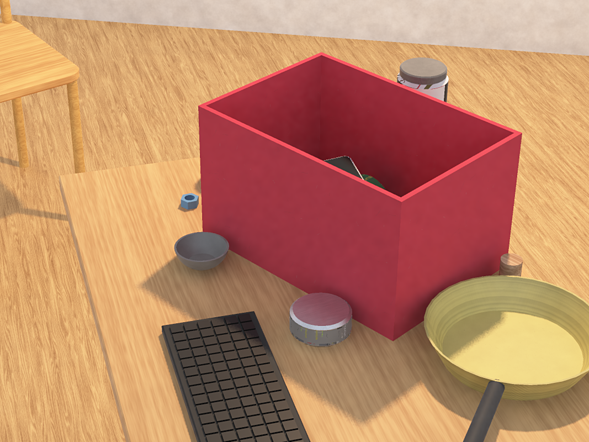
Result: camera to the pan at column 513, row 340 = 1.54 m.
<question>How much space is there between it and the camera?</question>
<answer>1.54 m.</answer>
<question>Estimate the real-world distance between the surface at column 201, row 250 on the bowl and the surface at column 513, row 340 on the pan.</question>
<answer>0.43 m.</answer>
